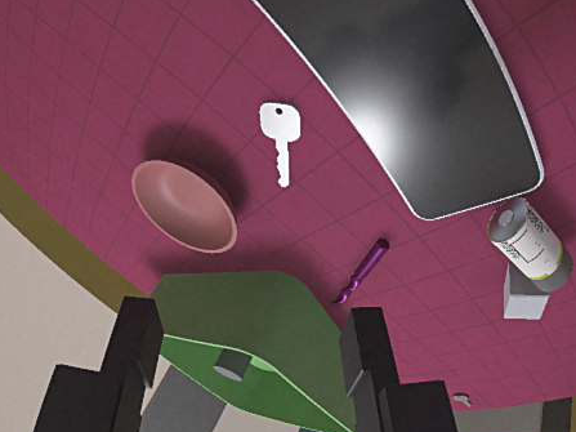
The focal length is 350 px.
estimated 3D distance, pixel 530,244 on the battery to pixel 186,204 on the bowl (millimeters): 216
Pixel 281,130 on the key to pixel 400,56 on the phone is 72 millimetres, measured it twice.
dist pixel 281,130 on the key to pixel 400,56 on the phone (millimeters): 72
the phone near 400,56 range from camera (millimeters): 119
